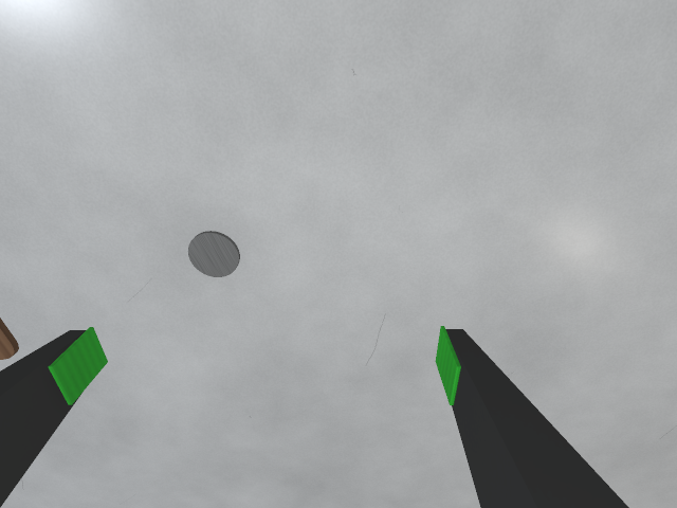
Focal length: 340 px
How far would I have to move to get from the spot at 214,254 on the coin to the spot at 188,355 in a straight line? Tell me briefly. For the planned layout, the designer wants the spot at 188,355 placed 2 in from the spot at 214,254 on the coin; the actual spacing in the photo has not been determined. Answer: 2.2 in or so.
